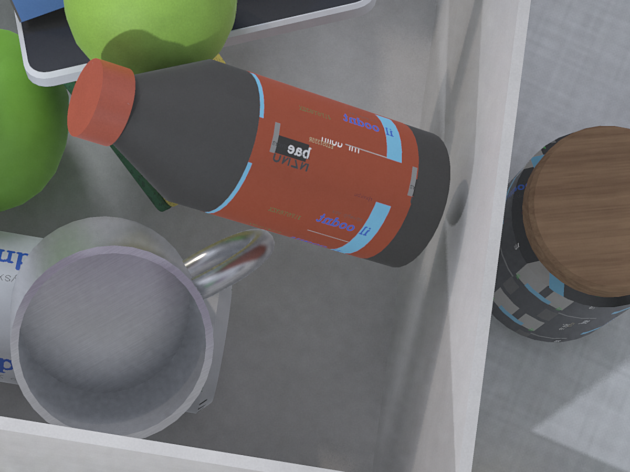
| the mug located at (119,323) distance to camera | 0.836 m |
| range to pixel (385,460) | 0.873 m |
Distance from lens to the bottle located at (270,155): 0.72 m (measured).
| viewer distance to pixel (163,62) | 0.738 m |
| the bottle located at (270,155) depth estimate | 0.72 m |
